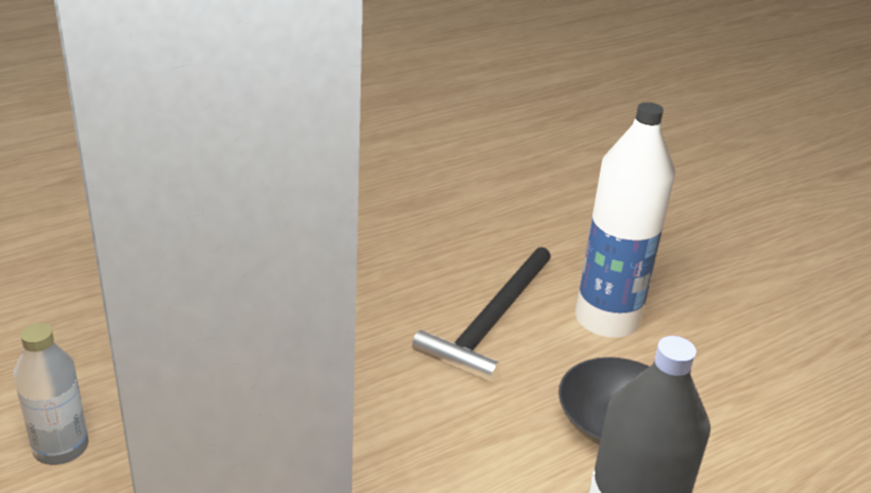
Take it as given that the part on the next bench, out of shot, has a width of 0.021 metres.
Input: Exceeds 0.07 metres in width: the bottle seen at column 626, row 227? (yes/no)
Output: Yes.
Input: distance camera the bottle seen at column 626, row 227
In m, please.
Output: 1.22
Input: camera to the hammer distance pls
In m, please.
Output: 1.28
